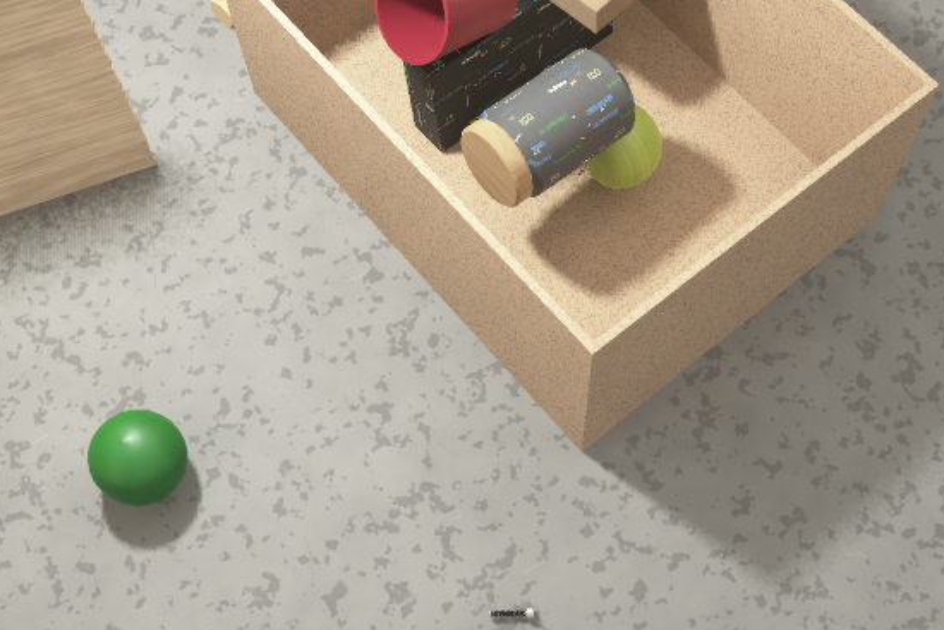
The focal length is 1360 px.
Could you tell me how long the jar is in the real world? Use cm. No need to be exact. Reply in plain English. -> 12 centimeters or so.
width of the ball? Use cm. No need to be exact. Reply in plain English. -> Around 6 centimeters across.
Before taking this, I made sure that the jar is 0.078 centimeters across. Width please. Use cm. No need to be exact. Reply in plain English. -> That 0.078 centimeters doesn't fit this picture. I'd estimate 7 centimeters.
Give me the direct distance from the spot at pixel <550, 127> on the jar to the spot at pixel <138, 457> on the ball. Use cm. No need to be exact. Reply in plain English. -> I'd say 35 centimeters.
